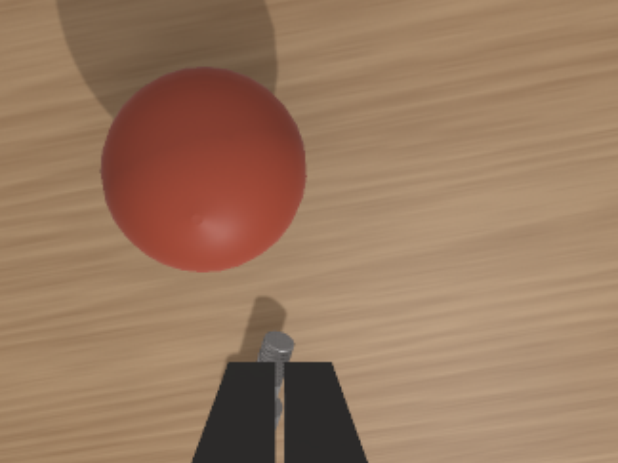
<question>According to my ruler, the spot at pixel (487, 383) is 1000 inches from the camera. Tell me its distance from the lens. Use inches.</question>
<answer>Roughly 10 inches. The 1000 inches figure must have the wrong number or unit.</answer>
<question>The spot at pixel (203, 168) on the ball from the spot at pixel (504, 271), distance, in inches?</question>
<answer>4 inches</answer>
